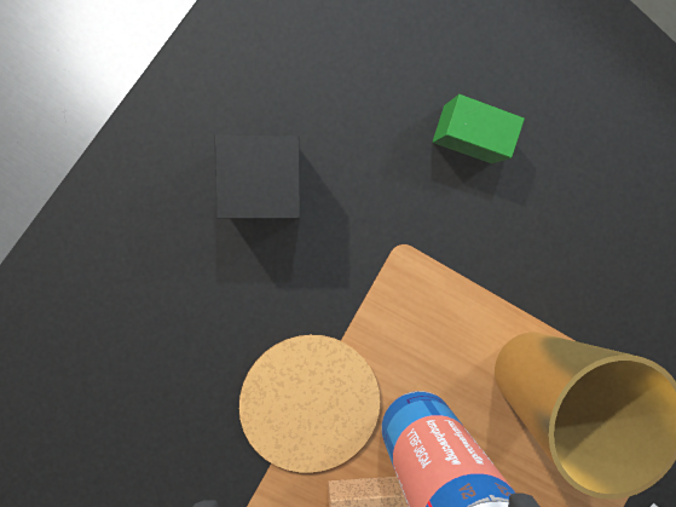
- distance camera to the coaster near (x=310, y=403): 31.4 centimeters
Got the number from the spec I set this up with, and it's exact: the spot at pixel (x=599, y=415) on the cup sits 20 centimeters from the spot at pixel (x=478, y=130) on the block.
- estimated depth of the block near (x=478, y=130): 27.7 centimeters
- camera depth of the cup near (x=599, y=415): 28.6 centimeters
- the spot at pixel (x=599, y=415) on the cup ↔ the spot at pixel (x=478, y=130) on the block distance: 20 centimeters
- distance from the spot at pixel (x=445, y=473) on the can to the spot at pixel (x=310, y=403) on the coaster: 11.6 centimeters
